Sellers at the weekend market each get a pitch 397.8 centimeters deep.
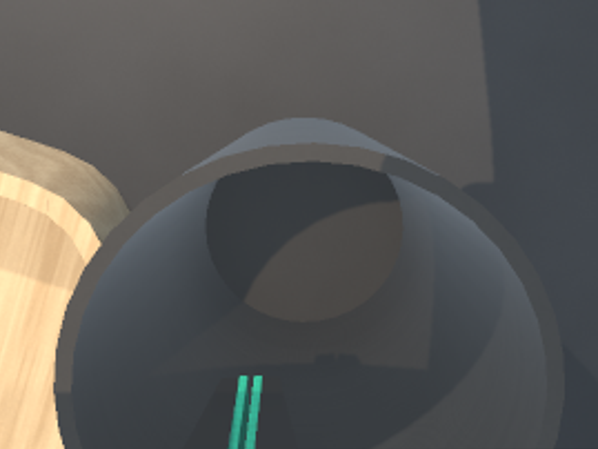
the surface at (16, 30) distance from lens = 26.8 centimeters
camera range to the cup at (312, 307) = 28.4 centimeters
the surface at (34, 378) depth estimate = 29 centimeters
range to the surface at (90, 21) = 26.7 centimeters
